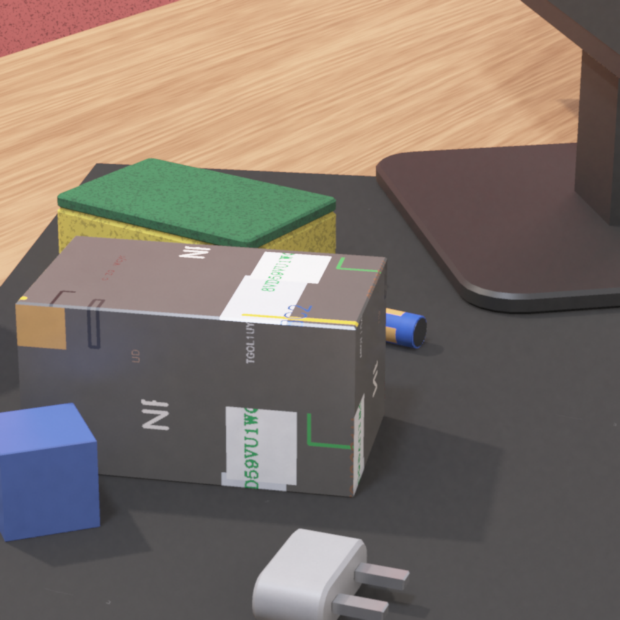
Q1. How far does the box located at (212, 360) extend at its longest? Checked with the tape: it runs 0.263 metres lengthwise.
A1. 0.263 metres

